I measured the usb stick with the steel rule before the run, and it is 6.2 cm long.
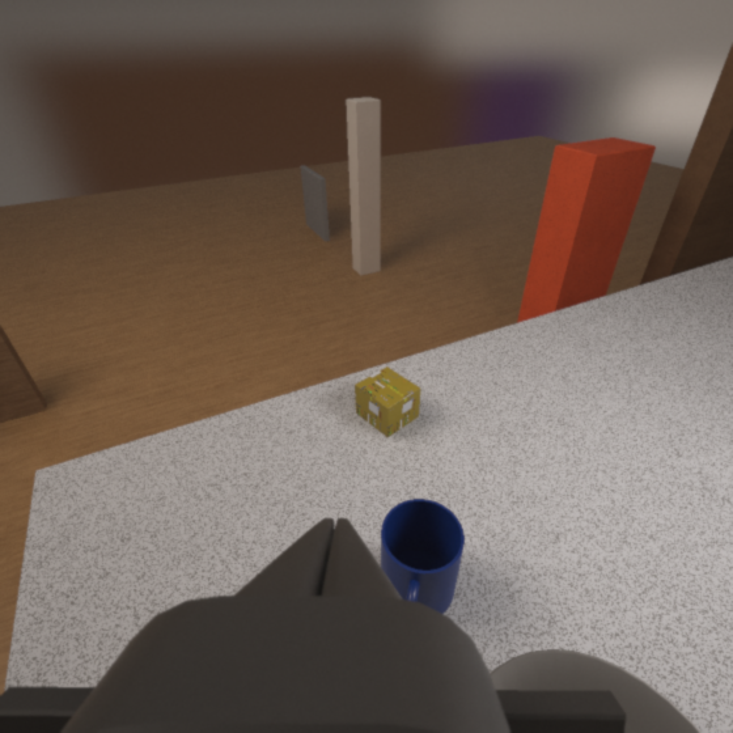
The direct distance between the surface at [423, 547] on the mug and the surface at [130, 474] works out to 42.1 cm.
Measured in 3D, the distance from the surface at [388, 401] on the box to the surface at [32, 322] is 227.8 cm.
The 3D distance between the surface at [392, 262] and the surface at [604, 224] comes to 139.1 cm.
